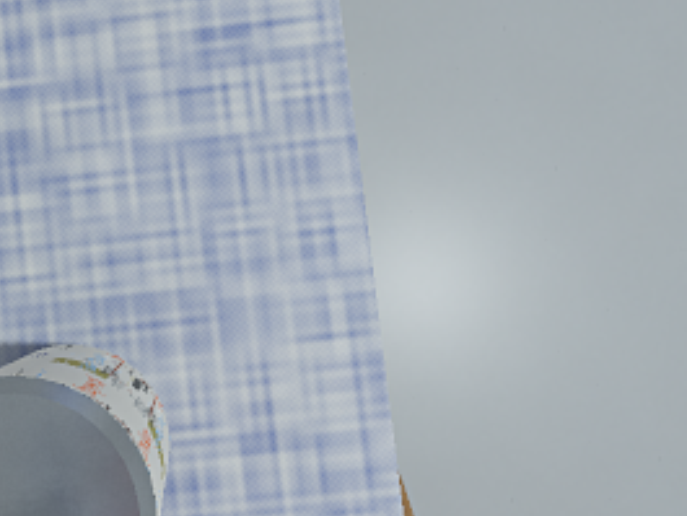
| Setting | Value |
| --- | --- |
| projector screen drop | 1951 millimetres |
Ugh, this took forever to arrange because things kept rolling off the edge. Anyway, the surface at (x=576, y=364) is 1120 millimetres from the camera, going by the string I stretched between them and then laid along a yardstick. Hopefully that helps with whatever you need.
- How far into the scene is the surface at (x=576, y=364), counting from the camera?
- 1120 millimetres
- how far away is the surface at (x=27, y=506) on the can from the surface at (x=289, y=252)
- 127 millimetres
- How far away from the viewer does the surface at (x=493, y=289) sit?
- 1105 millimetres
